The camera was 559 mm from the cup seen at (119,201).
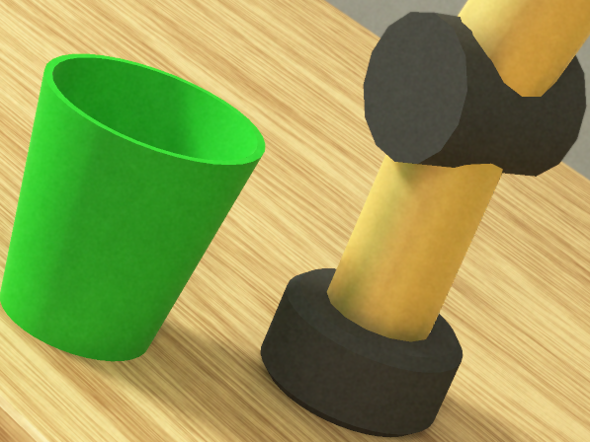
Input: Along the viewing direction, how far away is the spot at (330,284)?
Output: 613 mm
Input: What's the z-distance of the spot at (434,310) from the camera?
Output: 605 mm
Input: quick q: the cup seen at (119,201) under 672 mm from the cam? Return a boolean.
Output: True
